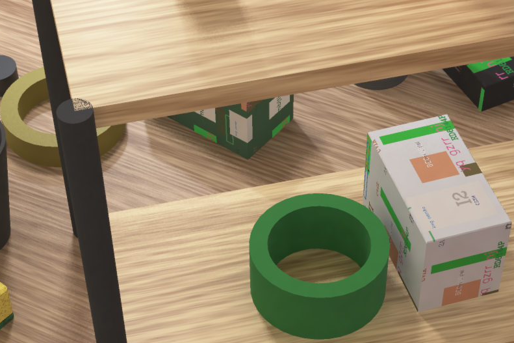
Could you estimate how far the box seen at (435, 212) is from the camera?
933 millimeters.

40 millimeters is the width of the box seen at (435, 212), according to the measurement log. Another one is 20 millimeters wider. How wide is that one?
60 millimeters.

